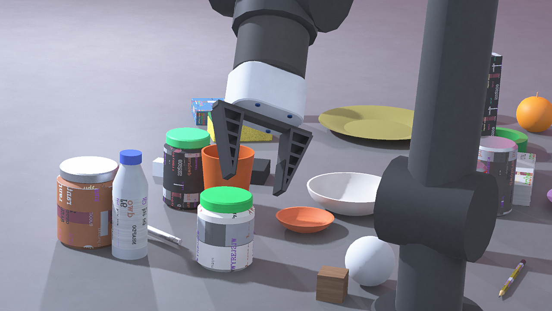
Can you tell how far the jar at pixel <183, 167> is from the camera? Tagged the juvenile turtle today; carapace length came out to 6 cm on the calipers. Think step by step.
Real size ≈ 6.0 cm
Opposite edges: (163, 165), (203, 171)
Size in pixels = √((203 - 163)² + (171 - 165)²) = 40 px
Focal length ≈ 1430 px
Depth = focal length · real size / size in pixels = 1430 · 6.0 / 40 = 214.5 cm
